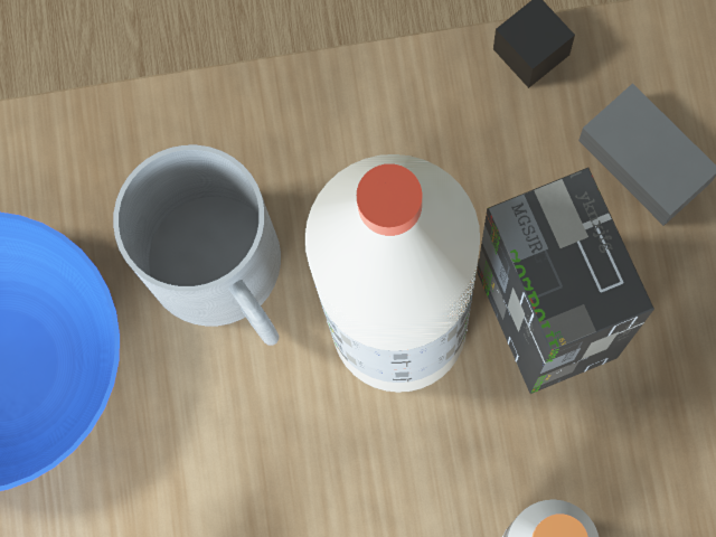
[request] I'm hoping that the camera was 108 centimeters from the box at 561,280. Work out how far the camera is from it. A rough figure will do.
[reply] 82 centimeters.
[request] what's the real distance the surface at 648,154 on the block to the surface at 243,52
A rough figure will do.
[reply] 95 centimeters.
